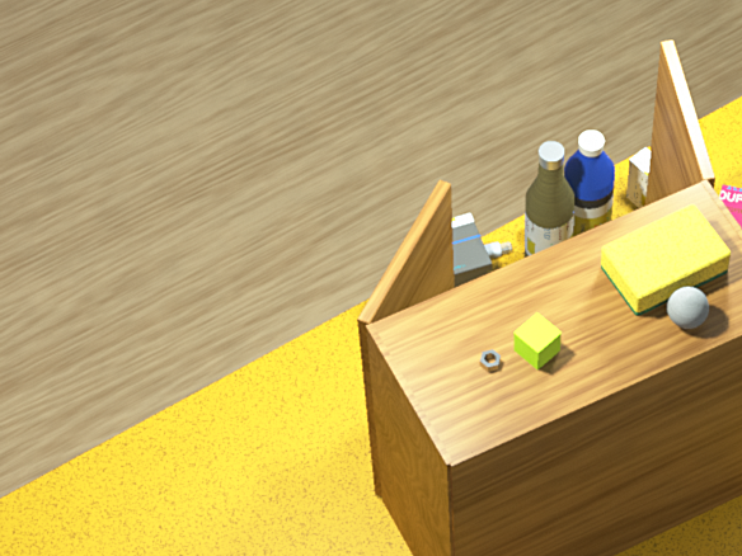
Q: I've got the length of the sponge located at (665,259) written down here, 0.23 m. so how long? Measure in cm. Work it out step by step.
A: Real size = 23.0 cm (from the question)
So the length is 23.0 cm.
